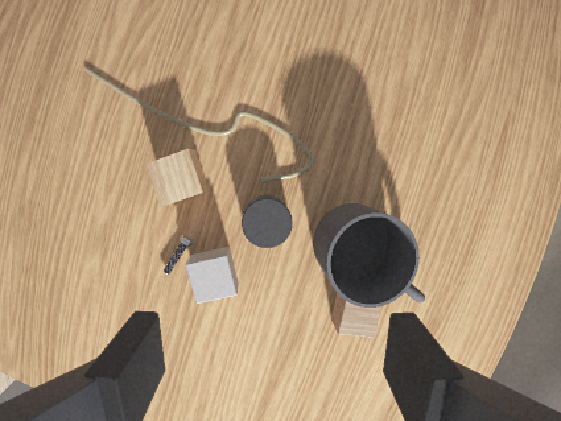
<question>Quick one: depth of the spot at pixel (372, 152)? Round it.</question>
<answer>approximately 38 centimetres</answer>
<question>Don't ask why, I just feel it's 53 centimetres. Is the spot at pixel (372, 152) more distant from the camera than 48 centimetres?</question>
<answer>no</answer>
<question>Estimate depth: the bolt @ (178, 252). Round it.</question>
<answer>approximately 37 centimetres</answer>
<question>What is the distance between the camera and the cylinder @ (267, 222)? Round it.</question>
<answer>approximately 34 centimetres</answer>
